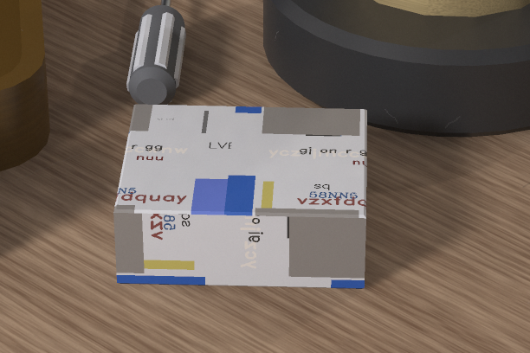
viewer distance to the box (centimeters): 67.6
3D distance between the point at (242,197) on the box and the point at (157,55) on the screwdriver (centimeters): 11.8
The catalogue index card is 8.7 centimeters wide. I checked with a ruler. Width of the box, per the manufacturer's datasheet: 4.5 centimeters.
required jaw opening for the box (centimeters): 4.5
